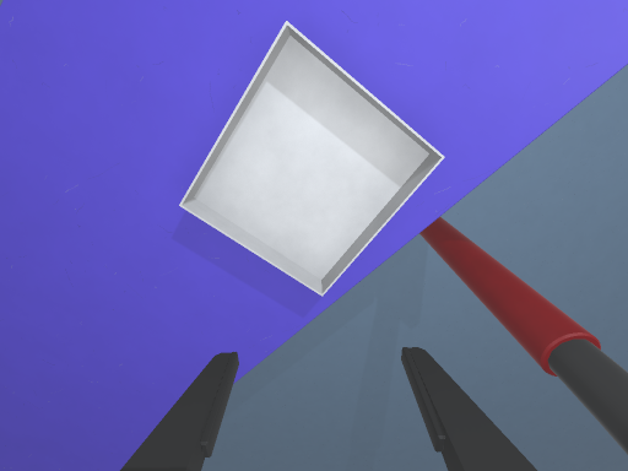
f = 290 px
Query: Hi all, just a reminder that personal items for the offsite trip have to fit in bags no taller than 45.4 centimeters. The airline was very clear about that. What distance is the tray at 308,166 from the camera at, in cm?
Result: 36.2
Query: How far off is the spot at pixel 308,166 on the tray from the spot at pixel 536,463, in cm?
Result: 267.4
